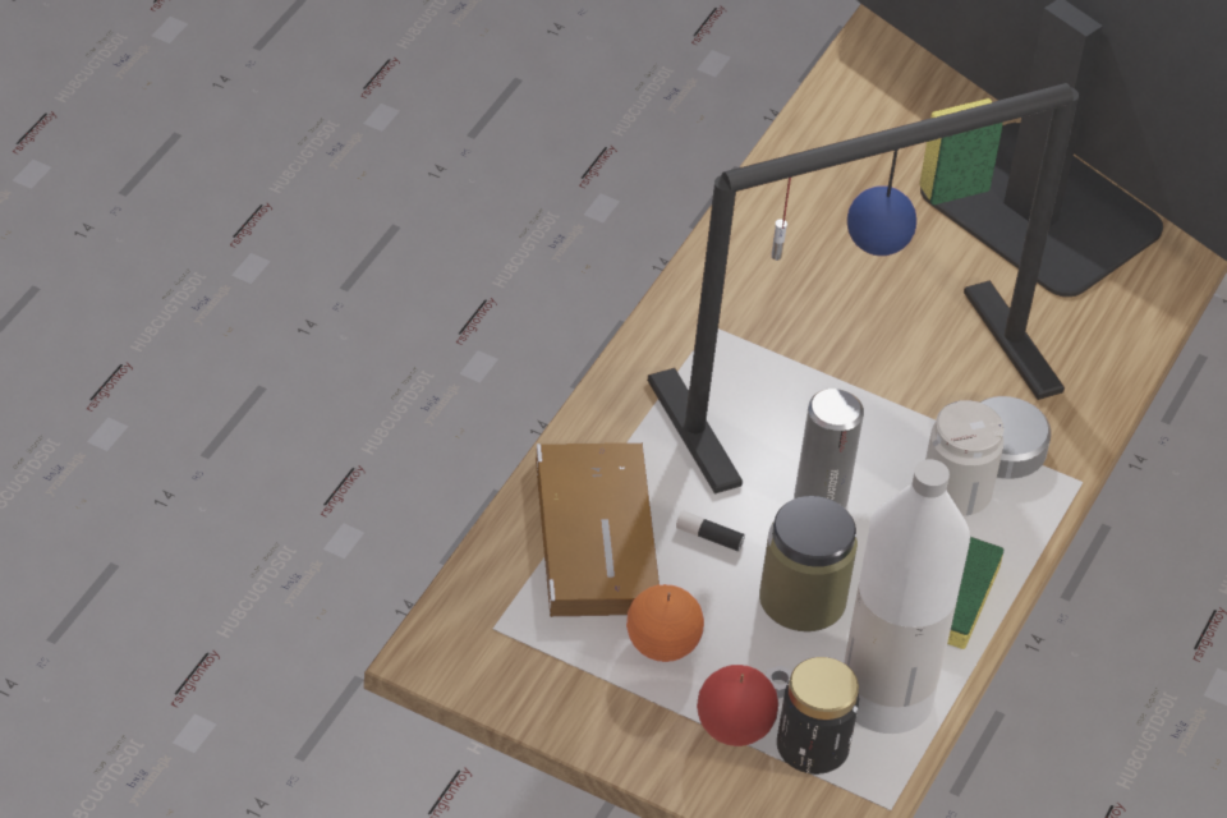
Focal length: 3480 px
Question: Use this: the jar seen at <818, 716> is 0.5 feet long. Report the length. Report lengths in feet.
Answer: 0.5 feet

